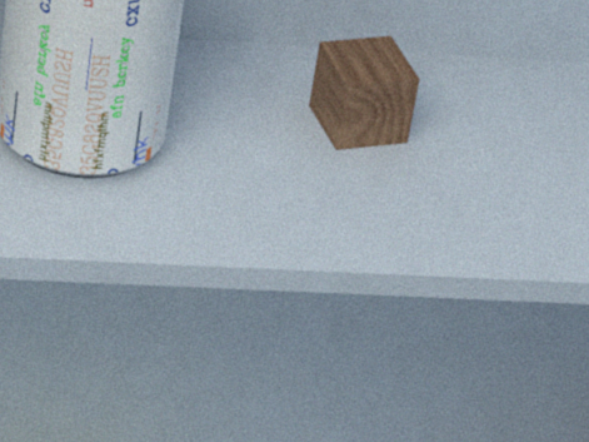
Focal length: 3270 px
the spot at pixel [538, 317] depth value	1.45 metres
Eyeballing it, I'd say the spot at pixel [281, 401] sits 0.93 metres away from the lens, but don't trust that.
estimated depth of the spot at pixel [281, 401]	1.46 metres
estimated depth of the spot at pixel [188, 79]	1.32 metres
